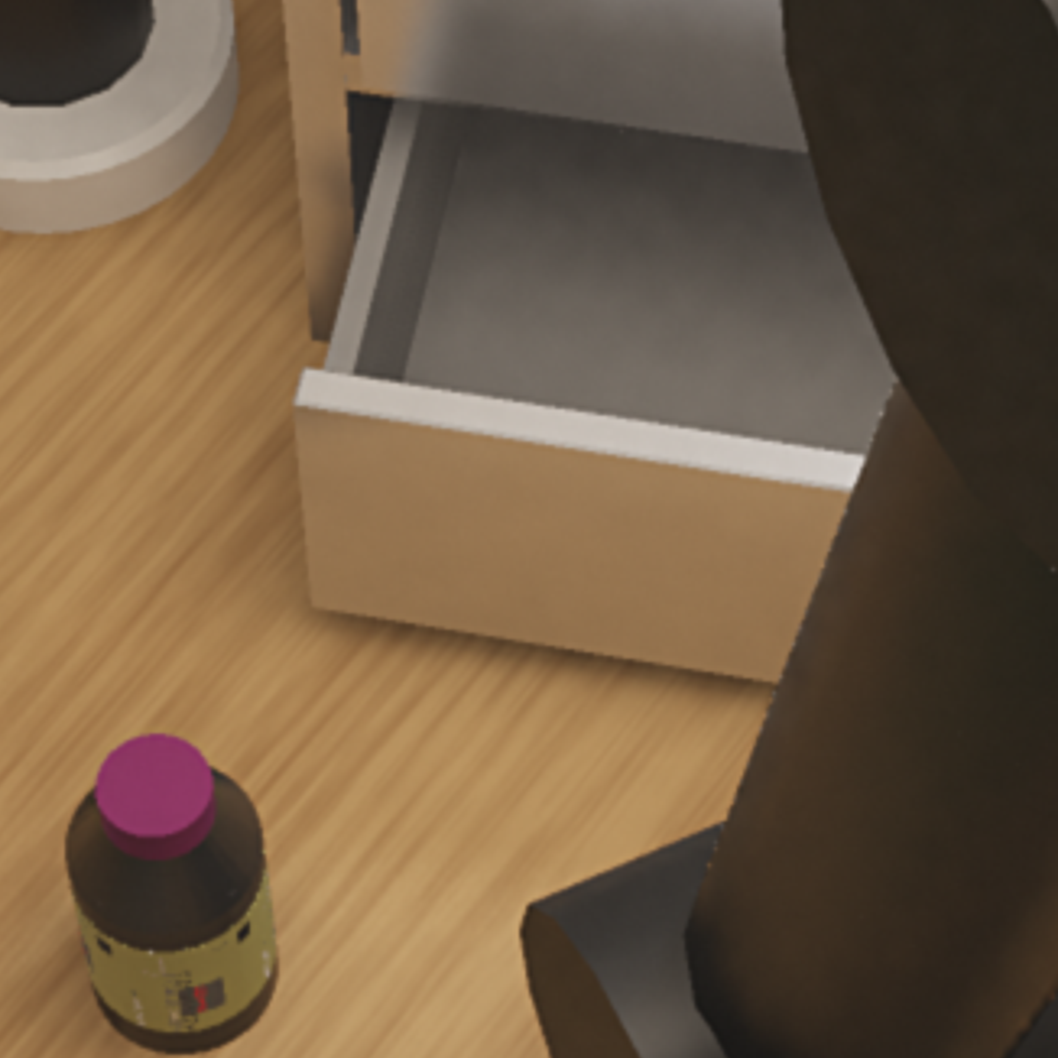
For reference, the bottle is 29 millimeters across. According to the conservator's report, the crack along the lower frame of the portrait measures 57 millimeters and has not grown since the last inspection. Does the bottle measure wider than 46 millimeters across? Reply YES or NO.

NO

